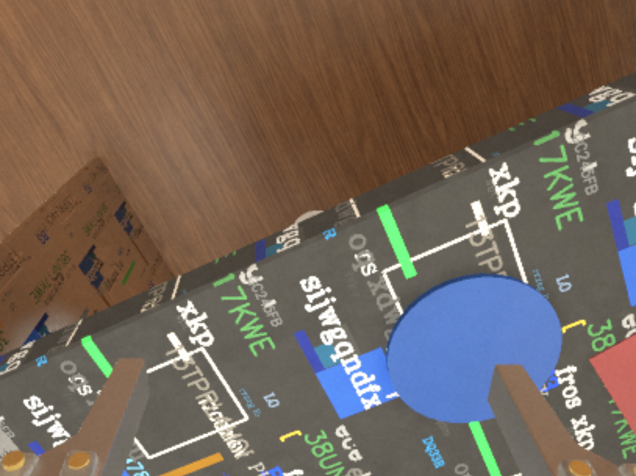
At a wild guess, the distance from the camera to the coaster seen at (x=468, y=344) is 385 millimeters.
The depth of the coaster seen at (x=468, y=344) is 286 millimeters.
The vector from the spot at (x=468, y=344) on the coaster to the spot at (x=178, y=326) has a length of 147 millimeters.
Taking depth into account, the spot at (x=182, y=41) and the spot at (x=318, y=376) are 656 millimeters apart.
